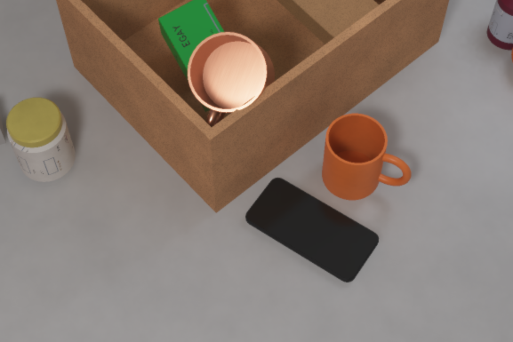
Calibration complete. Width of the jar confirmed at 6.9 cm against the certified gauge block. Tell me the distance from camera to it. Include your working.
Actual span = 6.9 cm (your figure)
Endpoints: (13, 150), (67, 128)
Span in the image = sqrt((67 - 13)^2 + (150 - 128)^2) = 58 px
Focal length ≈ 960 px
Depth = focal length * actual span / span in the image = 960 * 6.9 / 58 = 114.2 cm
